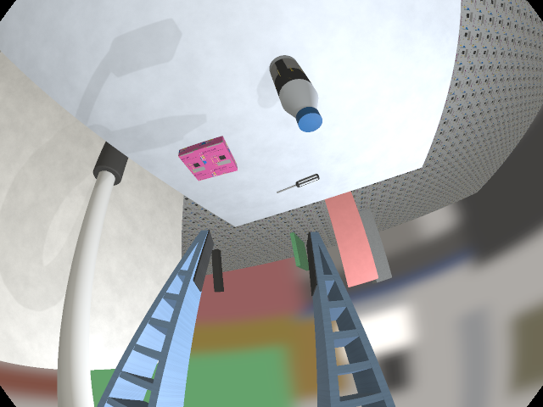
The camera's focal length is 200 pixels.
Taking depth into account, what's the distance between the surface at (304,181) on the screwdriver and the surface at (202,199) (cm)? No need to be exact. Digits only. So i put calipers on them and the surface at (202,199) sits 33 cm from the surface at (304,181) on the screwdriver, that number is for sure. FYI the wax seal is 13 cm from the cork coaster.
33
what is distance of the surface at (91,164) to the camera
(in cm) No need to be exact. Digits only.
56
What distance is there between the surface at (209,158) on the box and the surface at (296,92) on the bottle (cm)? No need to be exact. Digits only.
29
